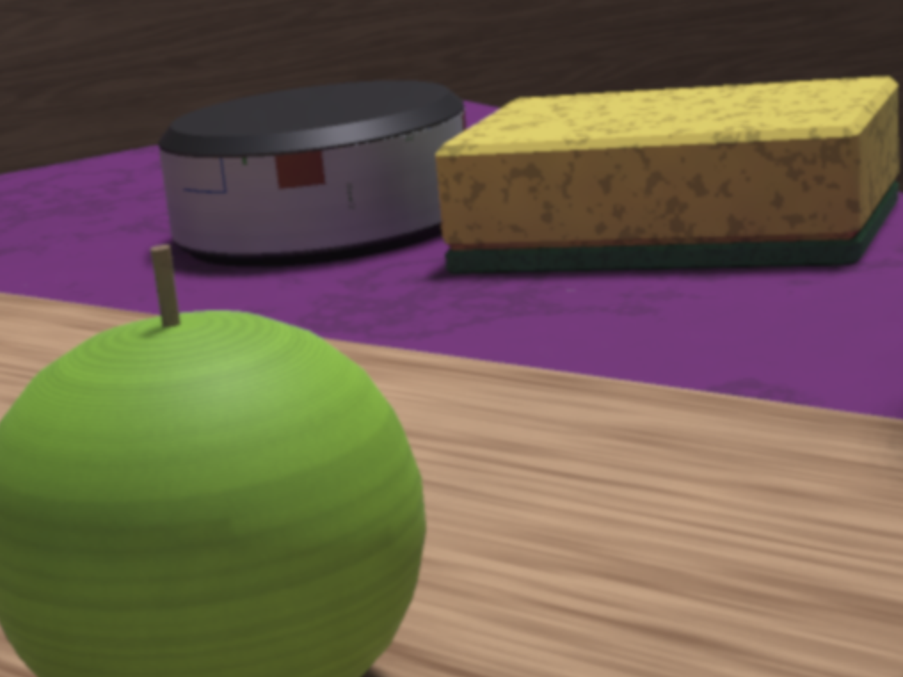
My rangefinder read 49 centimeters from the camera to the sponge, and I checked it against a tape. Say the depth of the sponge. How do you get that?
Distance = 49.0 cm (your figure)
Answer: 49.0 cm
